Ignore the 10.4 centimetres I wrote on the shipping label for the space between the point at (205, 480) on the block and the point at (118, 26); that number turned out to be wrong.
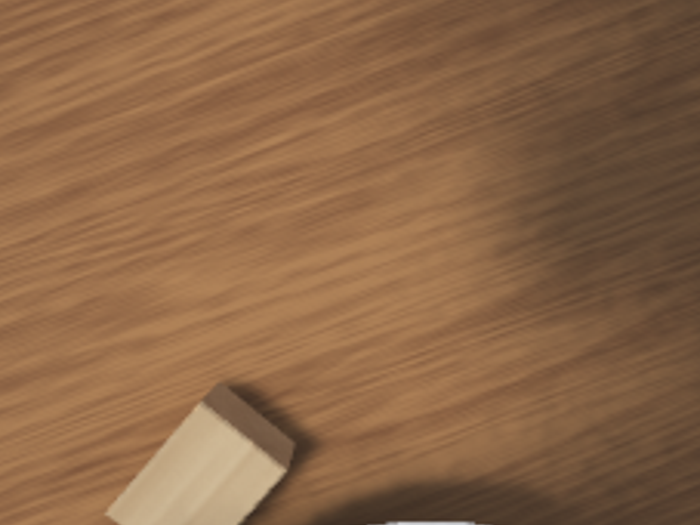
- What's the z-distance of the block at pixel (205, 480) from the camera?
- 14.5 centimetres
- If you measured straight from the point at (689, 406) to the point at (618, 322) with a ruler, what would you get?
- 3.1 centimetres
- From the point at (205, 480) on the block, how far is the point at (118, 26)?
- 10.8 centimetres
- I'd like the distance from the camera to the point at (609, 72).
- 16.4 centimetres
